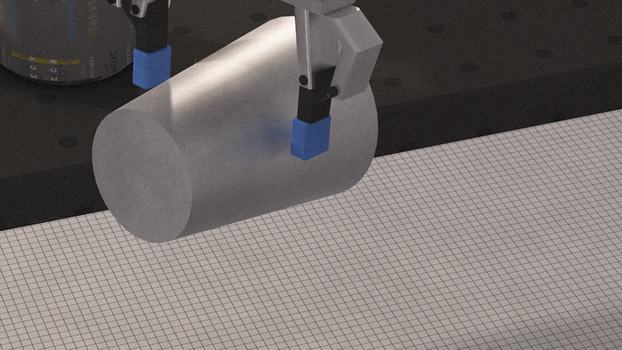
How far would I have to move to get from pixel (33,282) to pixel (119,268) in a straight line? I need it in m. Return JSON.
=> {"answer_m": 0.101}
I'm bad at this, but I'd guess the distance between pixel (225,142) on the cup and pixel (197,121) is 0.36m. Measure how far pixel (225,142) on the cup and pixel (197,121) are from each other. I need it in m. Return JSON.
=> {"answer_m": 0.014}
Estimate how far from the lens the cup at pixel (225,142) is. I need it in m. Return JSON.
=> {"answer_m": 0.87}
